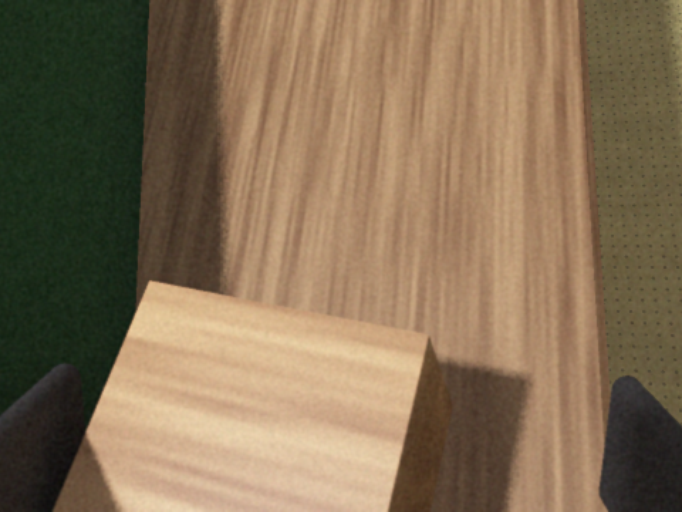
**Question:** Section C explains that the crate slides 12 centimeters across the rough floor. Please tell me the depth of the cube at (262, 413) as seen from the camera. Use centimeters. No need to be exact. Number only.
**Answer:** 9

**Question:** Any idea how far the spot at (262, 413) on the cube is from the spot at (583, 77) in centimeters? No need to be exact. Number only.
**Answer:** 12

